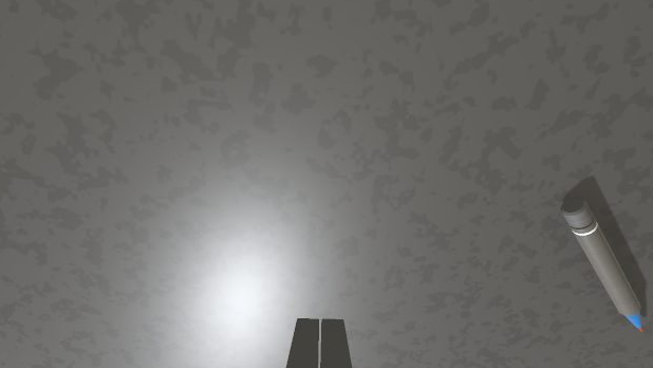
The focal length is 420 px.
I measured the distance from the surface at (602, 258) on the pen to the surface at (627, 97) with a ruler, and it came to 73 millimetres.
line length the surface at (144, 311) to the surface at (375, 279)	120 millimetres
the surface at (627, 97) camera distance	159 millimetres
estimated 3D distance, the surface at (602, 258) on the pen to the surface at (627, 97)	73 millimetres
